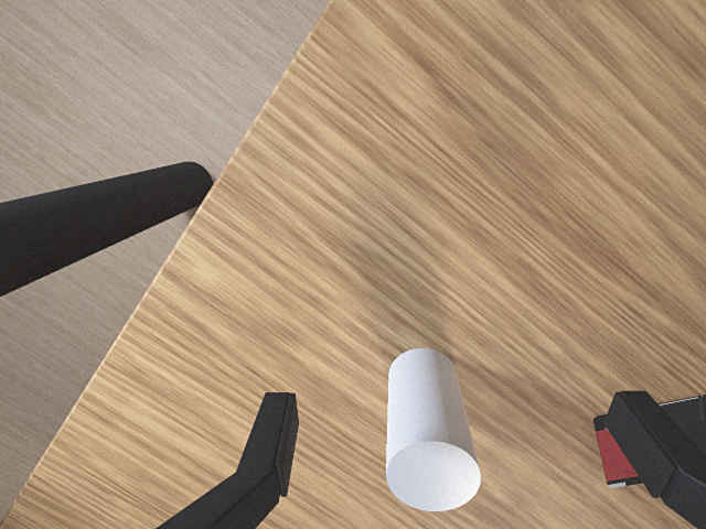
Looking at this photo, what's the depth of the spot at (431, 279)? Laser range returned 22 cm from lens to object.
The spot at (431, 279) is at a depth of 22 cm.
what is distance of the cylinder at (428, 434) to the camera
The z-distance from the camera to the cylinder at (428, 434) is 17.2 cm.
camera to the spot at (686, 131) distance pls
Along the camera's viewing axis, the spot at (686, 131) is 18.3 cm out.
